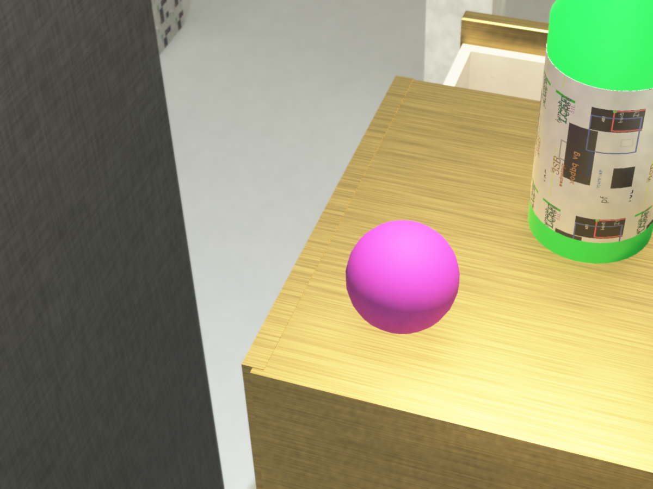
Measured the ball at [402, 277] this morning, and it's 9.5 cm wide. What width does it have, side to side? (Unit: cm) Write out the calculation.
True span ≈ 9.5 cm (as stated)
There's nothing to calculate: the width is 9.5 cm.
